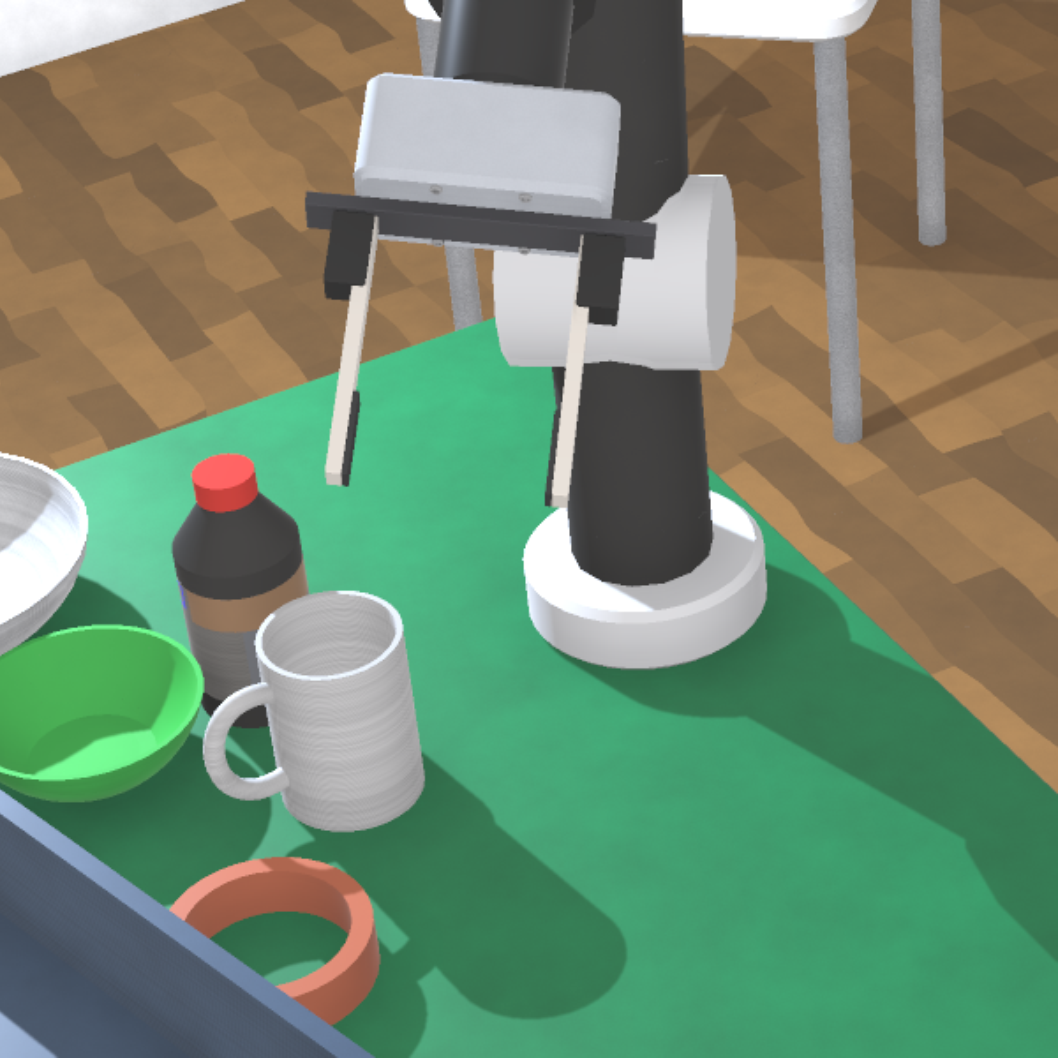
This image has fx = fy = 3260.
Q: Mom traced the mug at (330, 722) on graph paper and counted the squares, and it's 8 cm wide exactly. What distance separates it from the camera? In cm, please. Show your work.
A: Actual size ≈ 8.0 cm, as given
Edges: (206, 730), (412, 700)
Size in pixels = √((412 - 206)² + (730 - 700)²) = 208 px
Distance = focal length · actual size / size in pixels = 3260 · 8.0 / 208 = 125.4 cm
